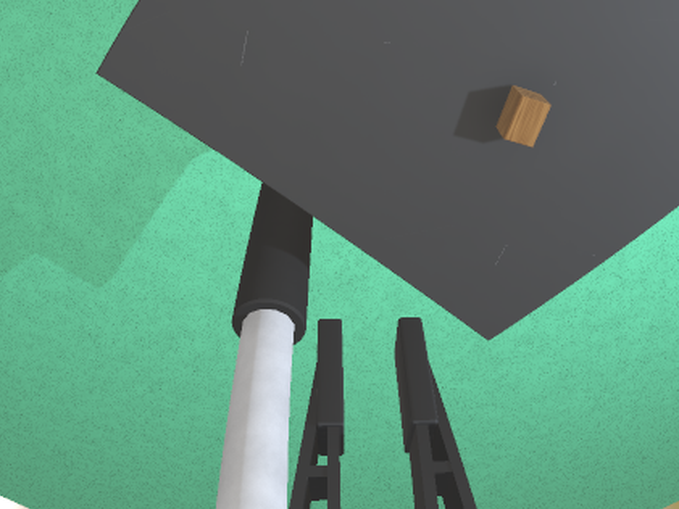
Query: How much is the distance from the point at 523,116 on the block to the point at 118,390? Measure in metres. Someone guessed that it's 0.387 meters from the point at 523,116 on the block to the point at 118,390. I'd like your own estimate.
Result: The segment joining the point at 523,116 on the block and the point at 118,390 has a length of 2.156 meters.
